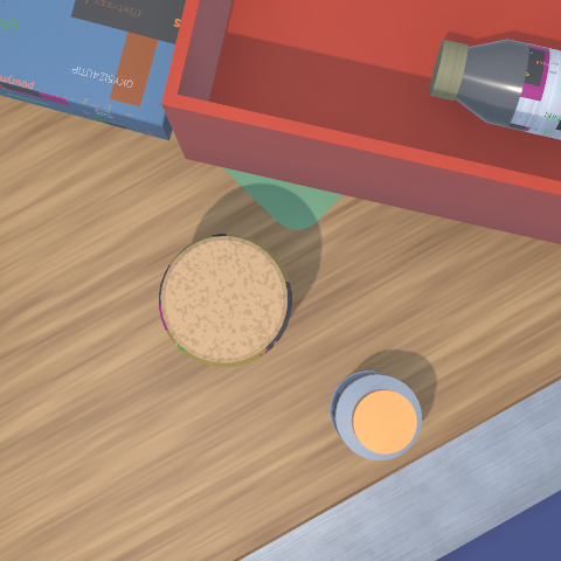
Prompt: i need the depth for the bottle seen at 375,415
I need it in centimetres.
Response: 60.1 cm.

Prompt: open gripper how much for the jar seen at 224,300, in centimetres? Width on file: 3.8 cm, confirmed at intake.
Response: 3.8 cm.

